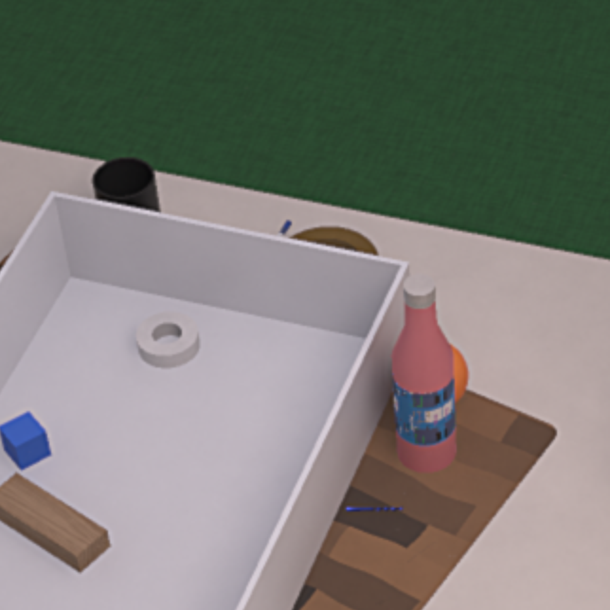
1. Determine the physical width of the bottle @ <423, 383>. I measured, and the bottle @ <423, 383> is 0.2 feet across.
0.2 feet.
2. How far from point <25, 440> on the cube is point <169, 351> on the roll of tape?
0.7 feet.
